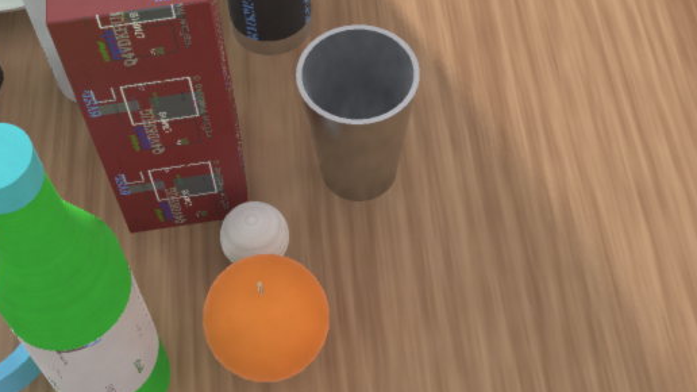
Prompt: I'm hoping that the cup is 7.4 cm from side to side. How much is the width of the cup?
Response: 5.9 cm

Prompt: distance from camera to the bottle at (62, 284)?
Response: 43.7 cm

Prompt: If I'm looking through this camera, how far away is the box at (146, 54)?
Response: 49.3 cm

